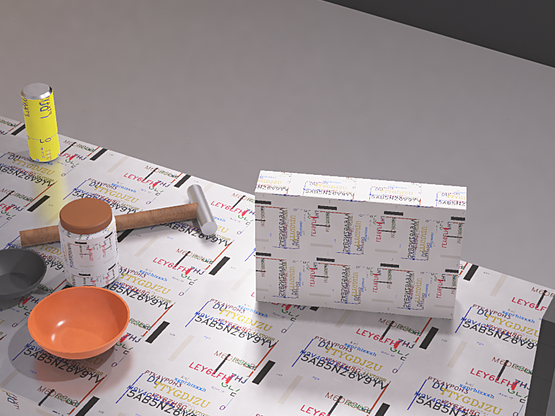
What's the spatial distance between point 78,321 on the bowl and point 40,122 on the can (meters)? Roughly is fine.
approx. 0.4 m
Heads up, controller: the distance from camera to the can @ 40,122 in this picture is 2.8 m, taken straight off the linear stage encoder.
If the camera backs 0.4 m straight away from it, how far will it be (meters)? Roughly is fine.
3.2 m
